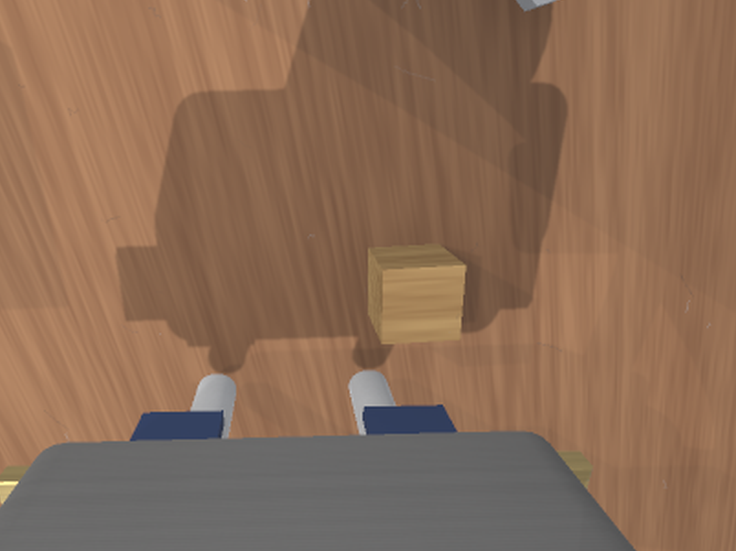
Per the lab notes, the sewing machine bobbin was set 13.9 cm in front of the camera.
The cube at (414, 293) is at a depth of 13.5 cm.
